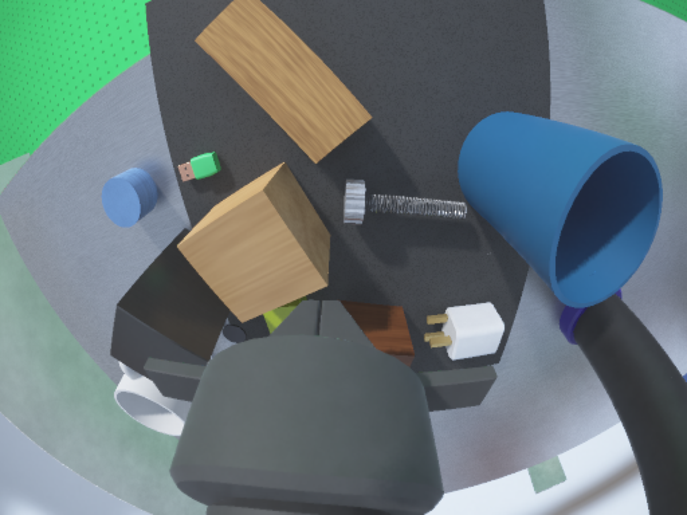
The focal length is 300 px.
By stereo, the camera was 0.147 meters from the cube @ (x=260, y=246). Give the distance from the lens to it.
0.147 meters
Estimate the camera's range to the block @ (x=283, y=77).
Roughly 0.133 meters
